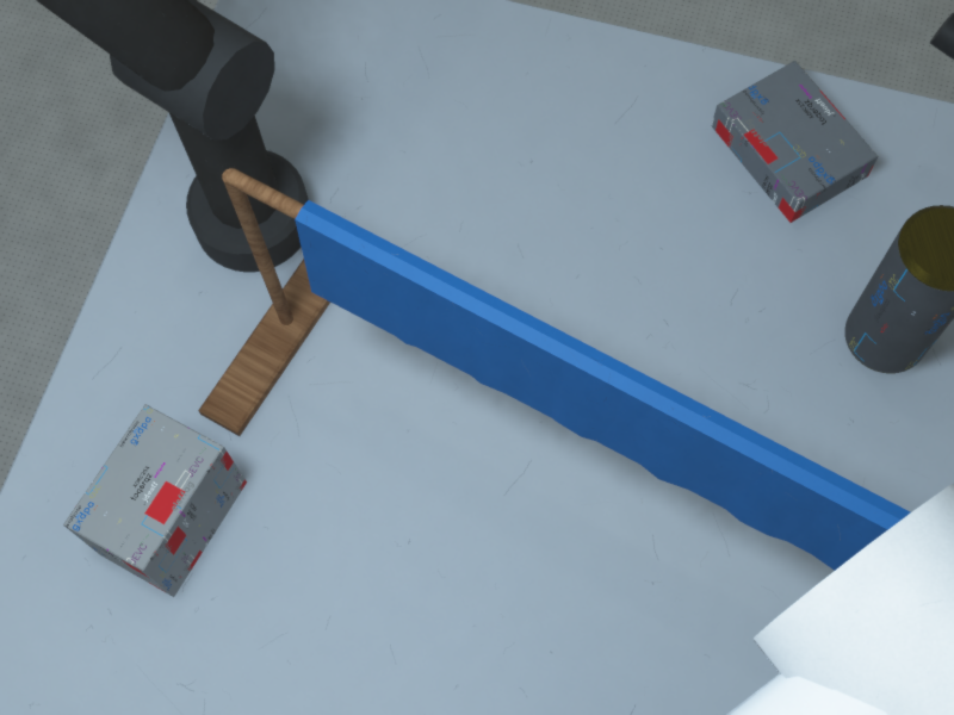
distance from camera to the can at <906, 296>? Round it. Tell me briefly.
The depth of the can at <906, 296> is 74 centimetres.
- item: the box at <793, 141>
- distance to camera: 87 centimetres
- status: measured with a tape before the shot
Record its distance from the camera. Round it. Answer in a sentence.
Measured from the camera, the box at <793, 141> is 87 centimetres away.
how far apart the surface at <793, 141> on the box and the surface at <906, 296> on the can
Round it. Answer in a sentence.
The Euclidean distance from the surface at <793, 141> on the box to the surface at <906, 296> on the can measures 17 centimetres.
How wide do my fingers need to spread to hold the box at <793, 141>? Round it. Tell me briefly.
For the box at <793, 141>, the width is 9 centimetres.
